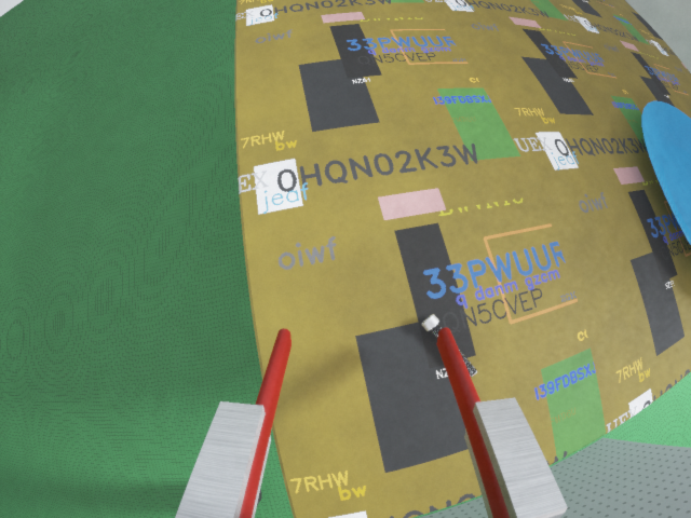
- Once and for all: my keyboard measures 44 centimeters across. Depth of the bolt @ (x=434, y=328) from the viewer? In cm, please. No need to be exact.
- approximately 19 centimeters
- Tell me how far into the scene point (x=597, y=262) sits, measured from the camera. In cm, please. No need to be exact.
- approximately 21 centimeters
